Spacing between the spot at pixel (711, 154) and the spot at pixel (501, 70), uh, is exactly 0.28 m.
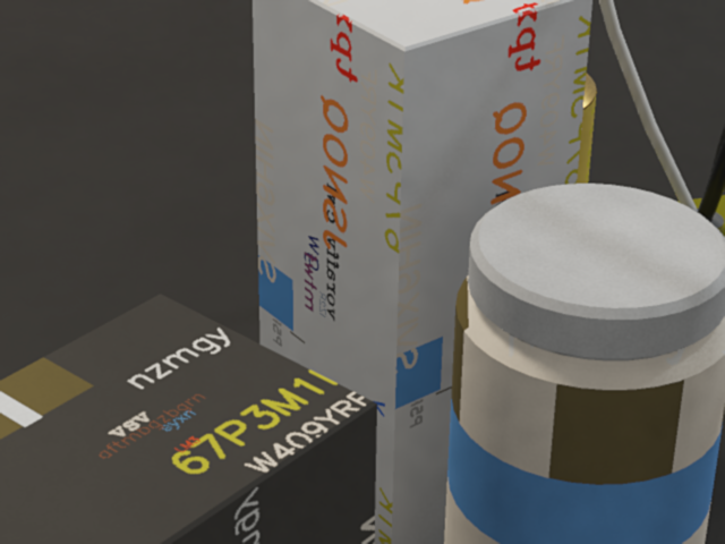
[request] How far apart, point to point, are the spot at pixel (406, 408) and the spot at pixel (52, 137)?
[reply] 0.28 m
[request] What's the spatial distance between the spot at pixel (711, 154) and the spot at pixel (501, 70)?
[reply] 0.28 m
